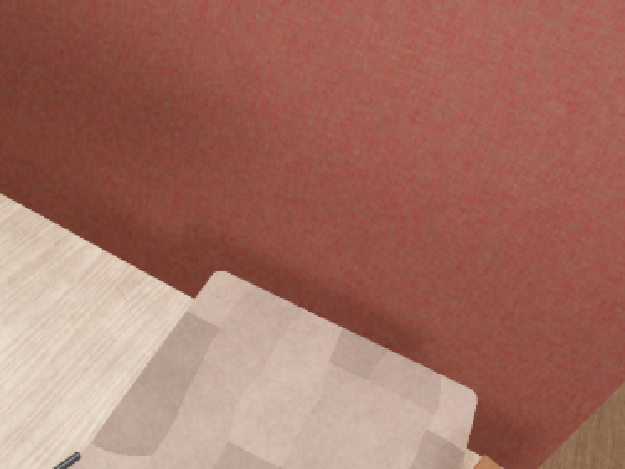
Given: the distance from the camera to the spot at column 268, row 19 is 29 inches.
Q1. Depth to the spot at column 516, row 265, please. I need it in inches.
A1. 31

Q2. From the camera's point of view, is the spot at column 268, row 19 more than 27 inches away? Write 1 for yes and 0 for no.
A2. 1

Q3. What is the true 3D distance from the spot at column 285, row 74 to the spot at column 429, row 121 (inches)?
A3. 6

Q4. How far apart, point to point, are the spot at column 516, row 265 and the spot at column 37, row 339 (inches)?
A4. 20

